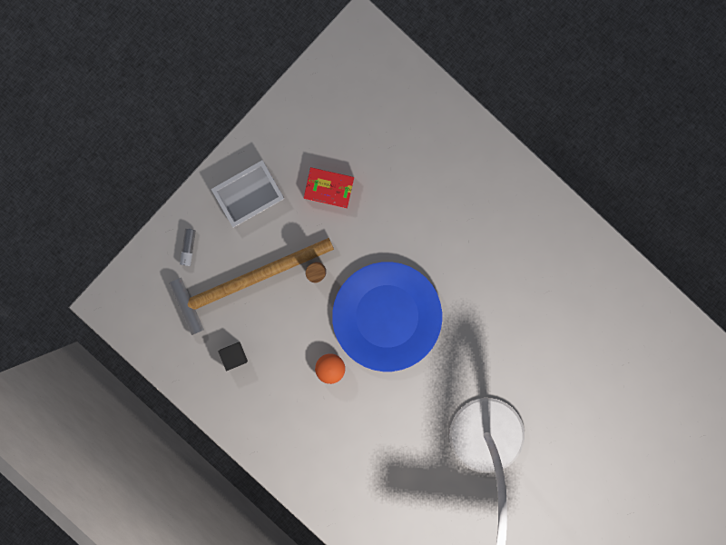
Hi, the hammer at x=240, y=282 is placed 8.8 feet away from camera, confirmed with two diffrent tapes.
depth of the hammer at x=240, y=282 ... 8.8 feet
